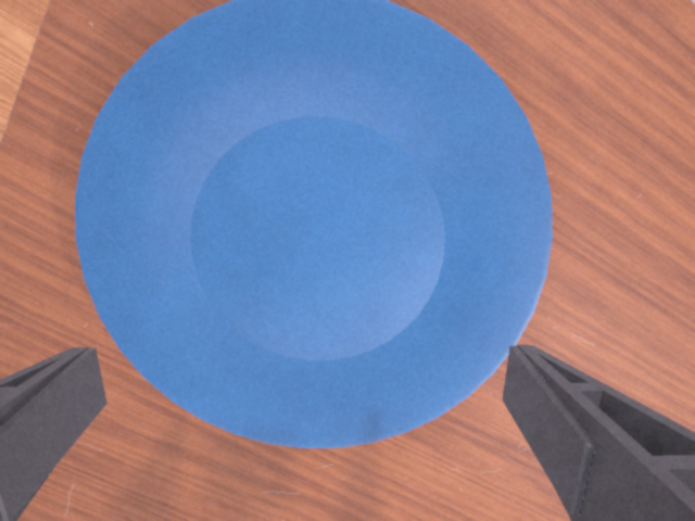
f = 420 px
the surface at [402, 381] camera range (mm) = 259
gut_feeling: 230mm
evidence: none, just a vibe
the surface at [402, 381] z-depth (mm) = 259
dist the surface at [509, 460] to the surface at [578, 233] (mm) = 167
